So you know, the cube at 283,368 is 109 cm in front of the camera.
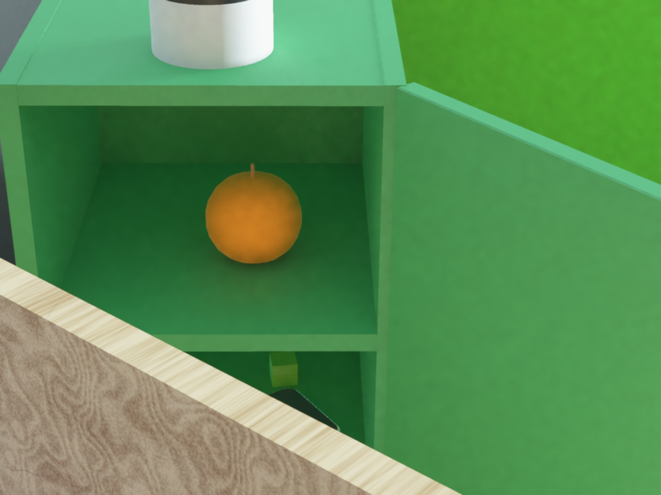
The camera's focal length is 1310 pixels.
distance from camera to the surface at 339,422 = 105 cm.
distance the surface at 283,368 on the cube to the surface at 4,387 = 51 cm.
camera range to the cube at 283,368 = 109 cm.
